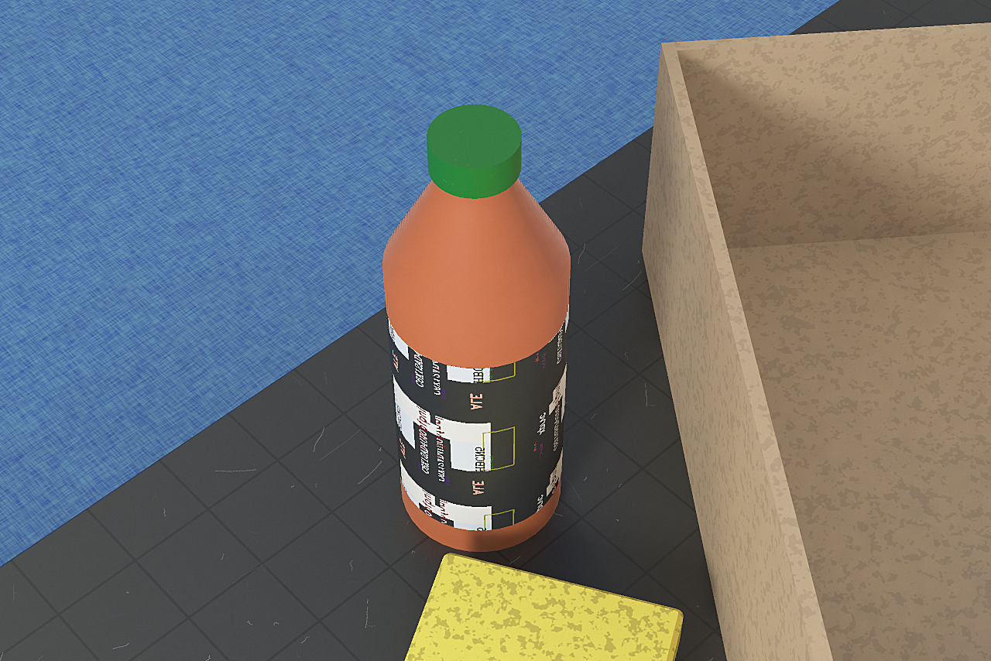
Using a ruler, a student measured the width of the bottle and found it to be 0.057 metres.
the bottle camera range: 0.484 metres
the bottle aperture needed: 0.057 metres
